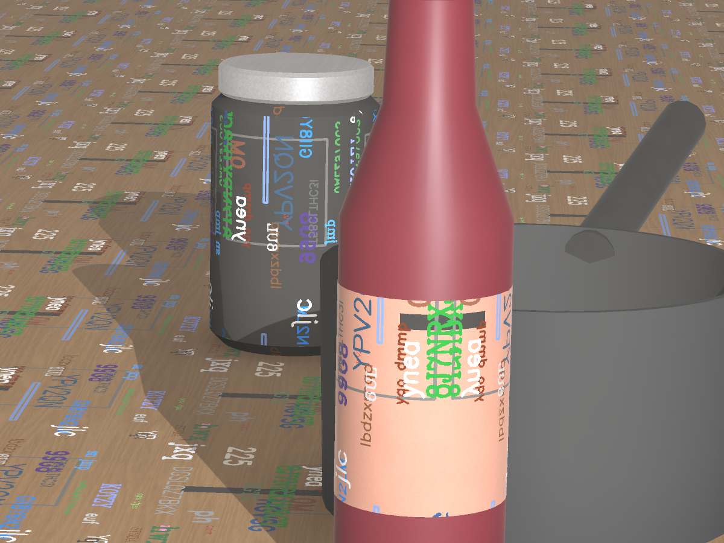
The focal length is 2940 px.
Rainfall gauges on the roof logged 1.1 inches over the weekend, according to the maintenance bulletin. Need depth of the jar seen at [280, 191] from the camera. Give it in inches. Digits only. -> 54
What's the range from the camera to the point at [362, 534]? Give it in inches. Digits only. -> 39.6
